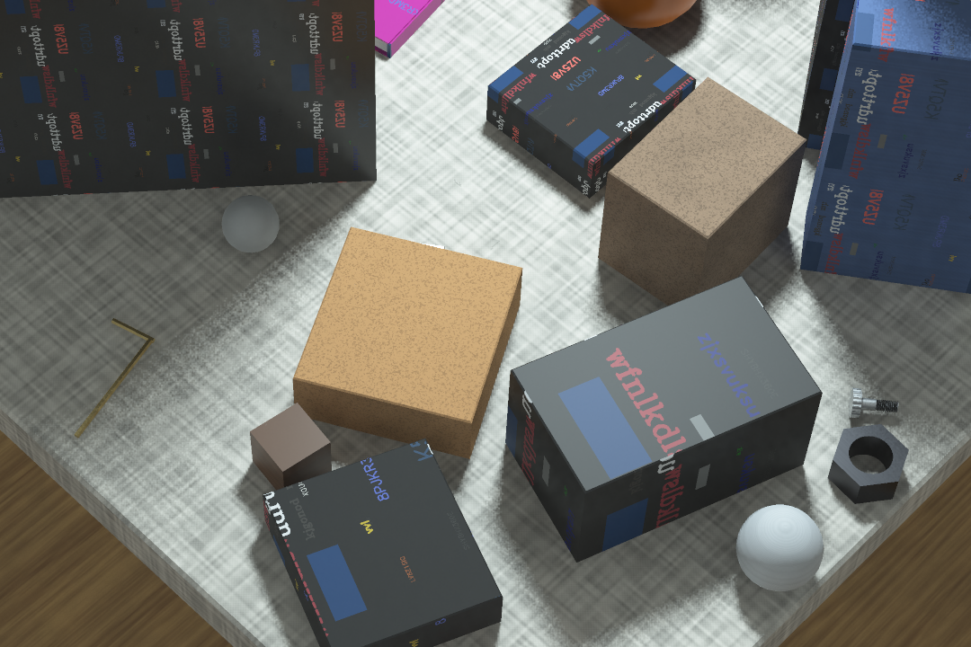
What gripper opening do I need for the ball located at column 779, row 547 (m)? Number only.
0.039
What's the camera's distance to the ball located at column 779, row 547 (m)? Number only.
1.106
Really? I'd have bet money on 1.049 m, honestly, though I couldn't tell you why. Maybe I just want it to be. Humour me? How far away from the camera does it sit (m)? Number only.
1.106
